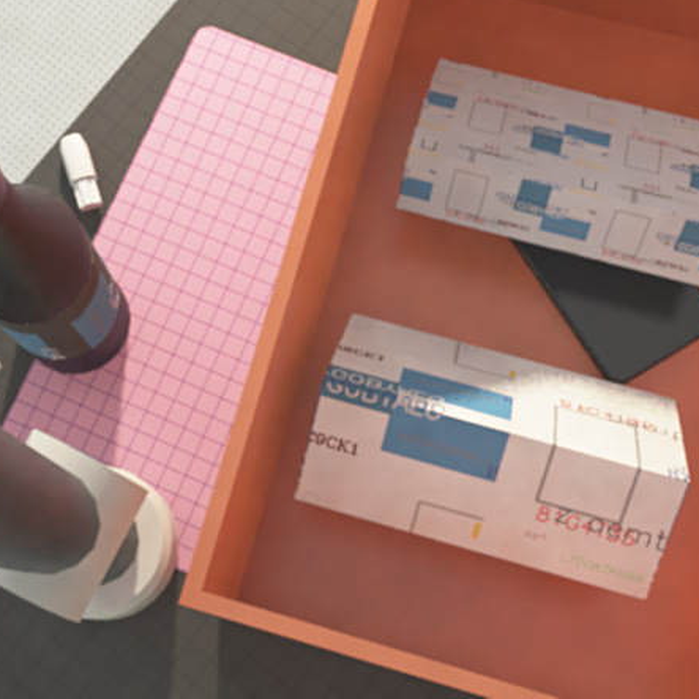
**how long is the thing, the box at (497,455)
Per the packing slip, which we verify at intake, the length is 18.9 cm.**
18.9 cm

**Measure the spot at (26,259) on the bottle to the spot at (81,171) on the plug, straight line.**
20.8 cm

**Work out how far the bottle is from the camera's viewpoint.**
63.3 cm

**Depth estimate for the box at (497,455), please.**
67.1 cm

